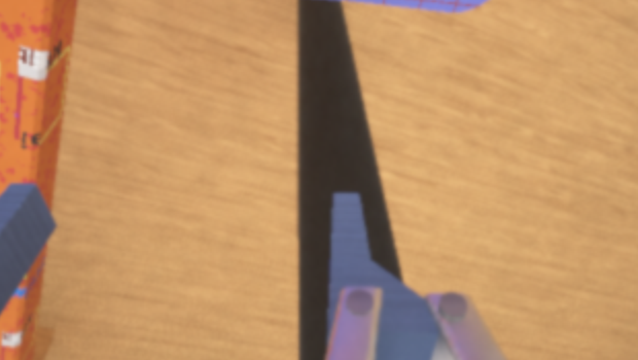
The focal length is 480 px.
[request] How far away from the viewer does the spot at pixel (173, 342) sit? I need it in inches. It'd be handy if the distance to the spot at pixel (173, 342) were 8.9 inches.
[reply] About 74.9 inches
